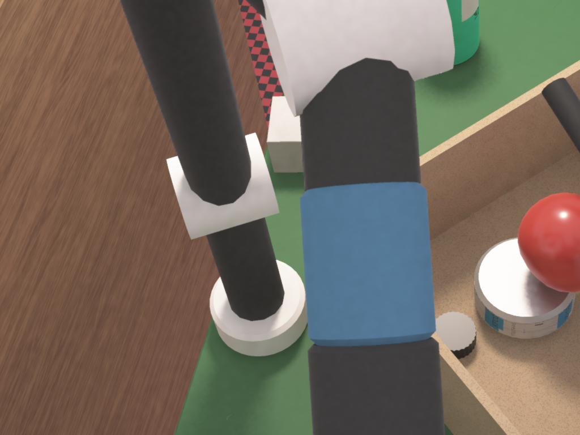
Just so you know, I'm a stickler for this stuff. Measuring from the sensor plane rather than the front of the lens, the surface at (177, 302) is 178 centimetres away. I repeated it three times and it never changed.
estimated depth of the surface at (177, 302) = 178 centimetres.
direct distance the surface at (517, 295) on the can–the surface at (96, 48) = 61 centimetres.
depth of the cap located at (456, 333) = 104 centimetres.
